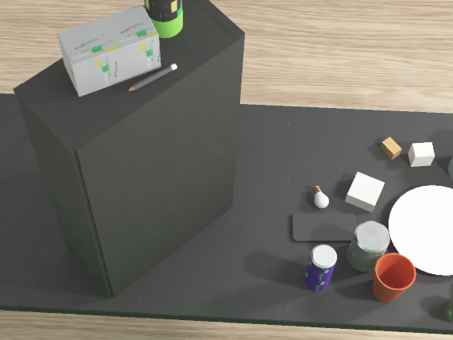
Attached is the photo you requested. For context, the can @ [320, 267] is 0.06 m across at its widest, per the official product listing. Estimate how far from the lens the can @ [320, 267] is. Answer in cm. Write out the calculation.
Physical size ~ 6.0 cm (your figure)
Edges: (308, 263), (331, 271)
Size in pixels = sqrt((331 - 308)**2 + (271 - 263)**2) = 24 px
Focal length ~ 840 px
Depth = focal length * physical size / size in pixels = 840 * 6.0 / 24 = 210.0 cm
